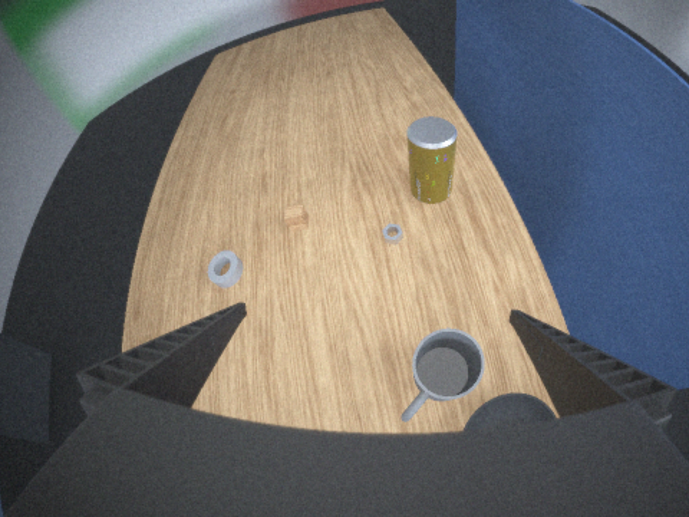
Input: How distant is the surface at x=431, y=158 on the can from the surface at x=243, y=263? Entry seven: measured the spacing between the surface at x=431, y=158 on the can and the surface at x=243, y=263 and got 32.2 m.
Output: That 32.2 m doesn't fit this picture. I'd estimate 32.2 cm.
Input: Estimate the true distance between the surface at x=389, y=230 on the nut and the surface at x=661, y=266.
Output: 54.6 cm
